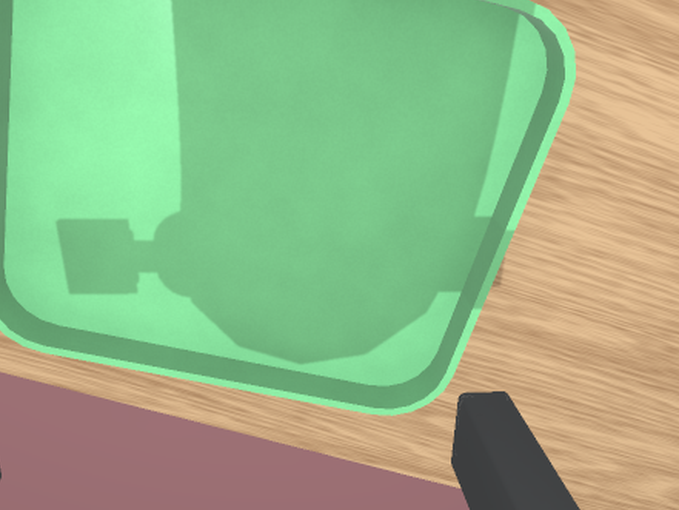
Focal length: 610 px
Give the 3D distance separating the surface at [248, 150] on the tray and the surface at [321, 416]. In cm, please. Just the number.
10.8

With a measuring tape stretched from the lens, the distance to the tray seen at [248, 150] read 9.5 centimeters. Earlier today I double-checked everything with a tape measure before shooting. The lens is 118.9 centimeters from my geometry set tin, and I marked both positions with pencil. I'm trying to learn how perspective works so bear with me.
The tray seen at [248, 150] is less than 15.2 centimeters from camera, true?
Yep

